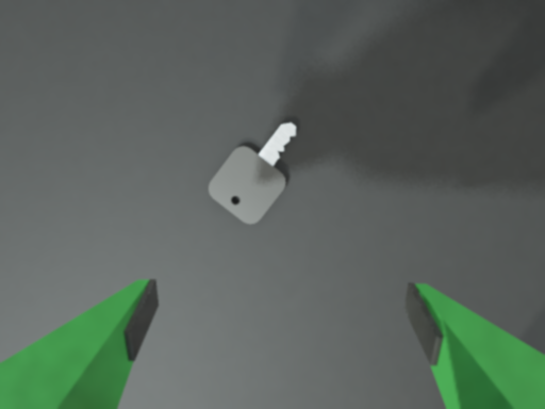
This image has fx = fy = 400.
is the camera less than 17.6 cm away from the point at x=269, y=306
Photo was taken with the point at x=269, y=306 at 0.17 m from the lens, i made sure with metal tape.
yes
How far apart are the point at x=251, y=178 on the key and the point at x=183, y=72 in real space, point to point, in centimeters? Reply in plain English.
Straight line: 5 cm.
